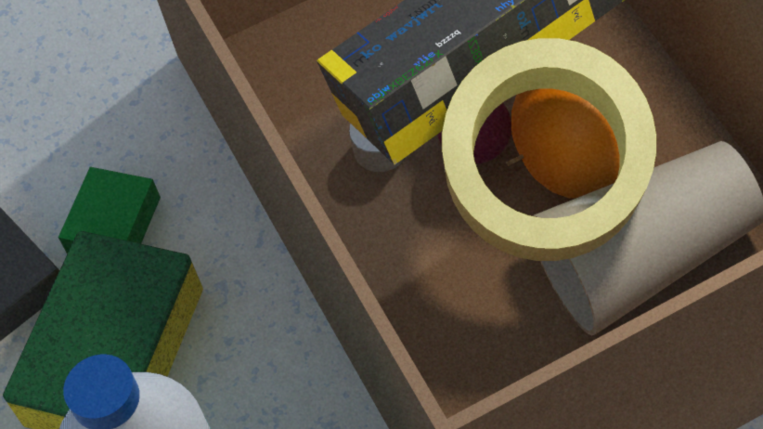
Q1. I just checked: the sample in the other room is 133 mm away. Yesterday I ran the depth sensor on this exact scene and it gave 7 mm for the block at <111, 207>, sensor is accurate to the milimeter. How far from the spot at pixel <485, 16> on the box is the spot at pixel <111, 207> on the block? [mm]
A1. 261 mm

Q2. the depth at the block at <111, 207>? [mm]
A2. That 7 mm doesn't fit this picture. I'd estimate 1024 mm.

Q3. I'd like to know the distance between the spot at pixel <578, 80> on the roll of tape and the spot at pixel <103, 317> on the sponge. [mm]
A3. 286 mm

